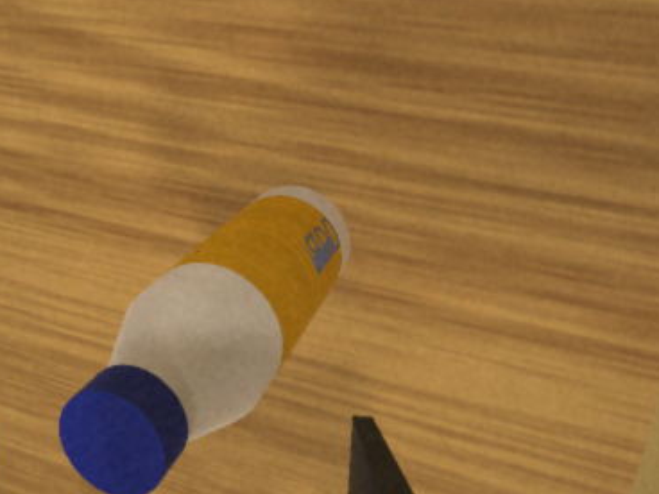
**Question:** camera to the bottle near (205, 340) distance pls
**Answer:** It's roughly 19 centimetres from the lens.

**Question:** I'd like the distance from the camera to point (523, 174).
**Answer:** Close to 28 centimetres.

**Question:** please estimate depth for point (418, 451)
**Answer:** Somewhere near 33 centimetres.

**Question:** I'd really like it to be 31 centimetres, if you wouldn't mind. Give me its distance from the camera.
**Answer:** Depth: 33 centimetres.

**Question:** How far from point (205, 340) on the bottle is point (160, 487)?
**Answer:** Approximately 22 centimetres.

